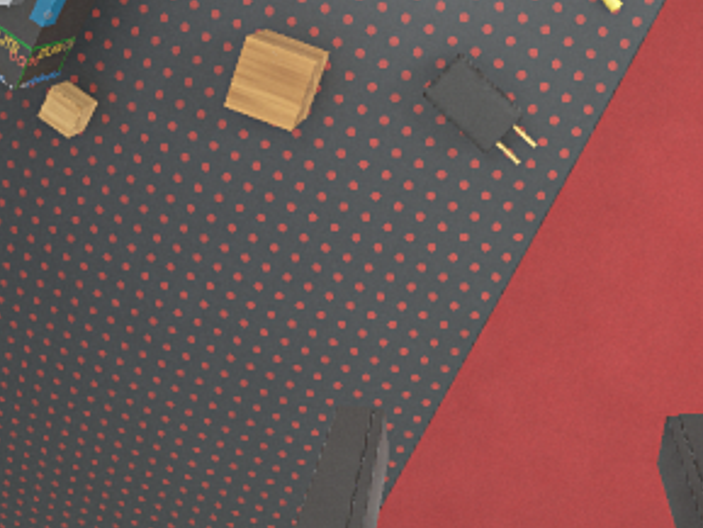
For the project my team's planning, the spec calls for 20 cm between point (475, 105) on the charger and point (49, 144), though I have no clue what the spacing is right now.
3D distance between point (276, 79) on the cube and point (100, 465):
32.9 cm.
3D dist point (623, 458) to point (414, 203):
93.9 cm.
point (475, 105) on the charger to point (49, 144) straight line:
26.2 cm.
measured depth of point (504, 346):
113.6 cm.
